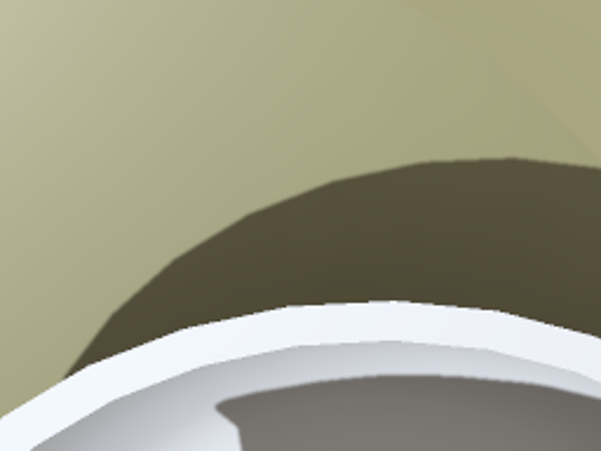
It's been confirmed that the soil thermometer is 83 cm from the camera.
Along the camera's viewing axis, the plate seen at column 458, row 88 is 11 cm out.
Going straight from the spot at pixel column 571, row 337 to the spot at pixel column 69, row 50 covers 4 cm.
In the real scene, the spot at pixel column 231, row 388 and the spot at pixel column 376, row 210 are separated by 2 cm, point to point.
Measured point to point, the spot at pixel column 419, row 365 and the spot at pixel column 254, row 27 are 3 cm apart.
